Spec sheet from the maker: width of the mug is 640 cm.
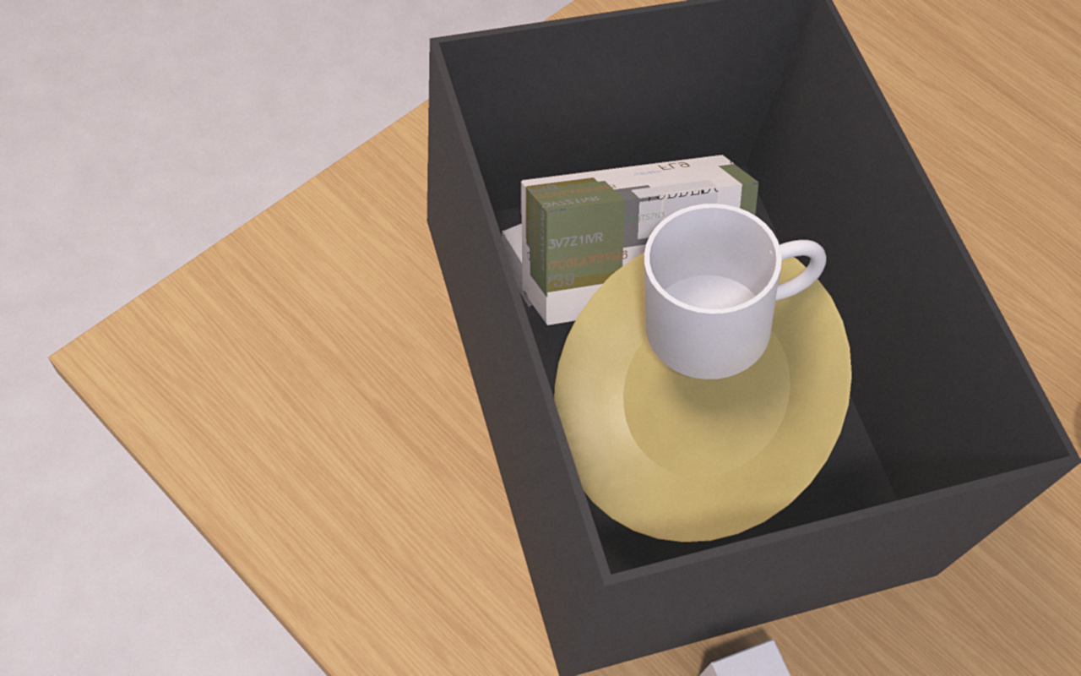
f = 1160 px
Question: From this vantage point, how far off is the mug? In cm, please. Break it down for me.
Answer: 640 cm can't be right, so I'll go by the picture.
Actual span ≈ 9.1 cm
Opposite edges: (644, 261), (772, 318)
Span in pixels = √((772 - 644)² + (318 - 261)²) = 140 px
Depth = focal length × actual span / span in pixels = 1160 × 9.1 / 140 = 75.4 cm
